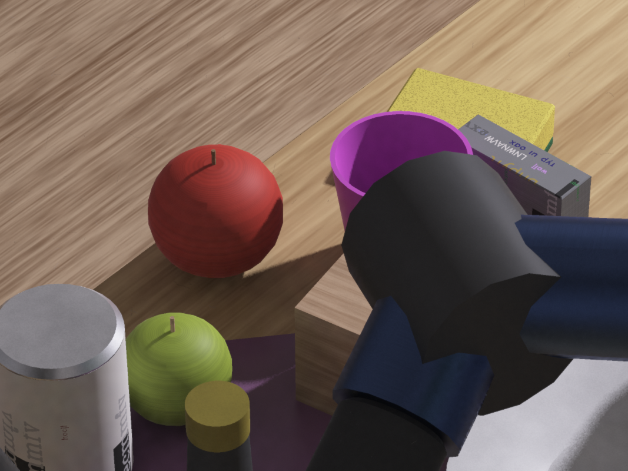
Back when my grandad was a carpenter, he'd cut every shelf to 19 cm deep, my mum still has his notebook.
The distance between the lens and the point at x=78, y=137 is 302 cm.
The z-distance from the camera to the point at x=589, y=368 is 169 cm.
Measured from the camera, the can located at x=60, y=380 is 156 cm away.
